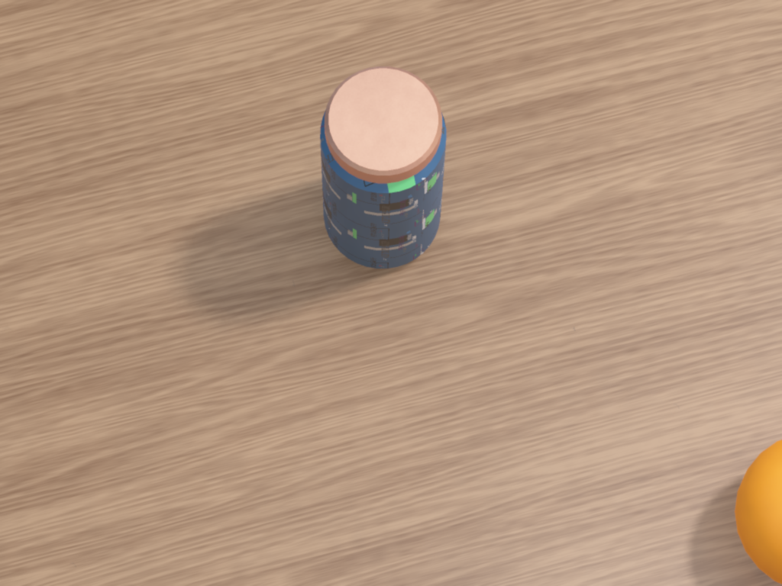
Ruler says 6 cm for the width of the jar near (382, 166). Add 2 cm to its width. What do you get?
8 cm.
